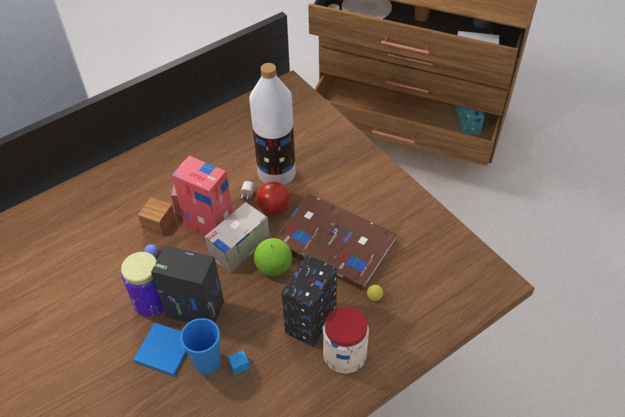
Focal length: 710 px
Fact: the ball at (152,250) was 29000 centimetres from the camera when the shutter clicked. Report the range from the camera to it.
I think there's been a mix-up: it looks like 148 centimetres, not 29000 centimetres.
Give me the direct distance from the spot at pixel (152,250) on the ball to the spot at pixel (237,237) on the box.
About 19 centimetres, straight-line.
